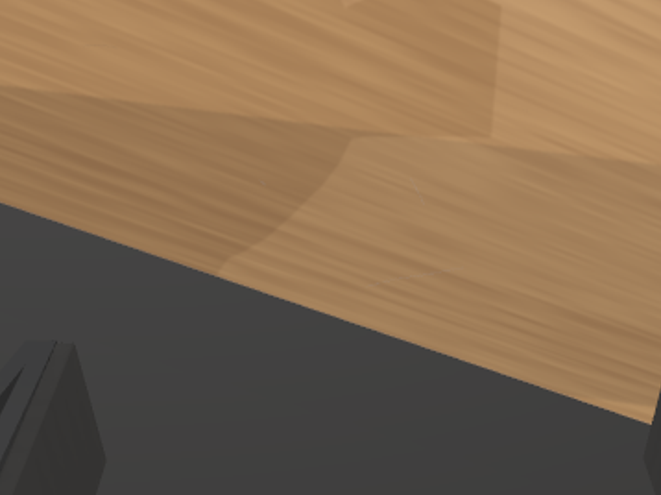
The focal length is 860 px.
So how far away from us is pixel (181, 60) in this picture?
23 cm
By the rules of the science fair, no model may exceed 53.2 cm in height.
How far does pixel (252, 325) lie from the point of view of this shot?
135.6 cm
